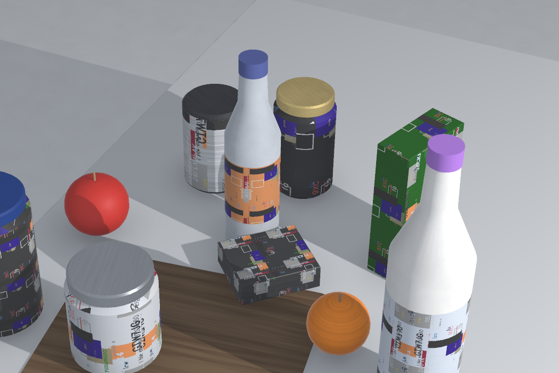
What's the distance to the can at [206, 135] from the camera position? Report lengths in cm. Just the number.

135

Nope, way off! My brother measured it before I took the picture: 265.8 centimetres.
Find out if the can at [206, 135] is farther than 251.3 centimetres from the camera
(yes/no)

yes

